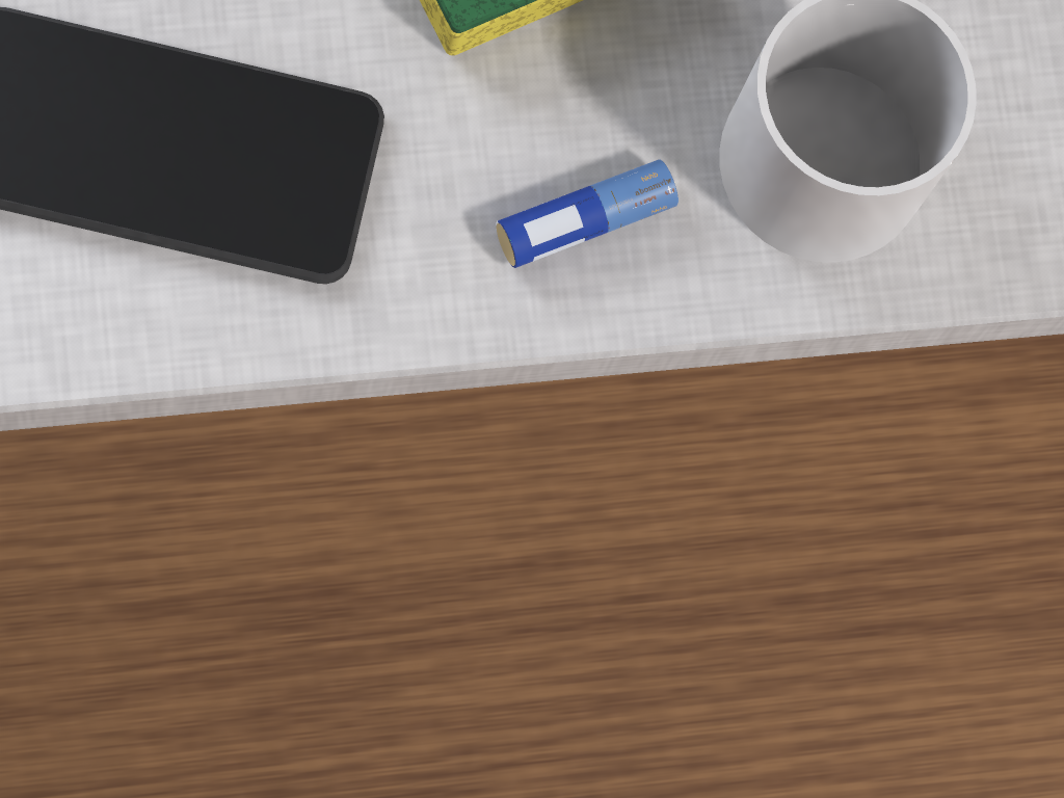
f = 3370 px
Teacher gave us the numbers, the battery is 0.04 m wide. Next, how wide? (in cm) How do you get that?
True size ≈ 4.0 cm (your figure)
Answer: 4.0 cm
